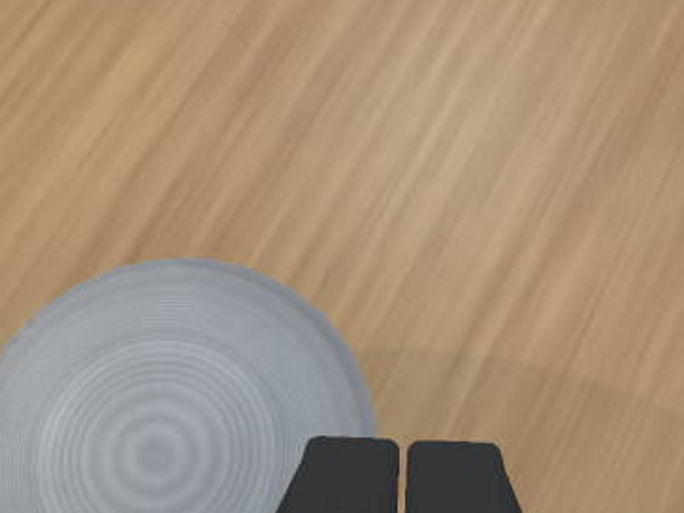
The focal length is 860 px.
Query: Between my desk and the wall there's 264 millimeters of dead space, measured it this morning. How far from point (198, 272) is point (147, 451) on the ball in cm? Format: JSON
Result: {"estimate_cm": 3.1}
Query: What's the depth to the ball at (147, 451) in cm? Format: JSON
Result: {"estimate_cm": 11.7}
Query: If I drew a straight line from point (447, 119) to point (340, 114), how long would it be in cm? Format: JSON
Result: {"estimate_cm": 2.6}
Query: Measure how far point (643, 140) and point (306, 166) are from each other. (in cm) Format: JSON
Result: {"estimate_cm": 8.3}
